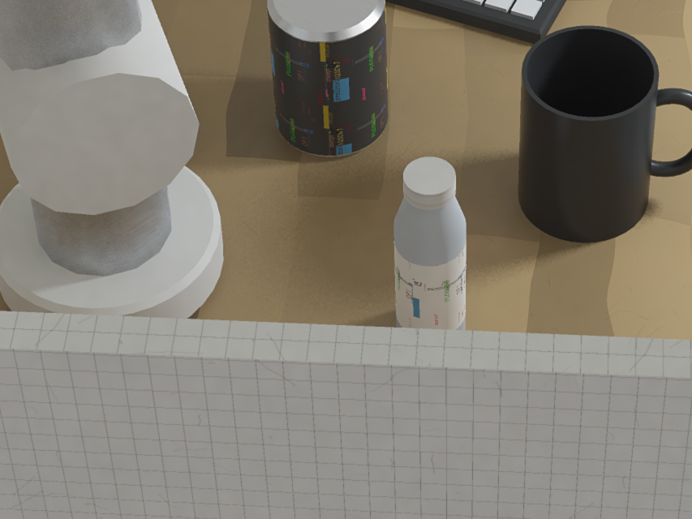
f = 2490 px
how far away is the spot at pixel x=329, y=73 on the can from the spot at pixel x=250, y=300 About 15.1 centimetres.
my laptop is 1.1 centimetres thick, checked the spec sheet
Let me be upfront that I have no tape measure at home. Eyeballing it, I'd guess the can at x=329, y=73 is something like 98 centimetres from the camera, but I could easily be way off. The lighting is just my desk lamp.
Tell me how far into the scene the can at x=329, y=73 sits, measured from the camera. The camera is 155.5 centimetres from the can at x=329, y=73.
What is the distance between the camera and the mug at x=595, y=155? 150.1 centimetres or so.
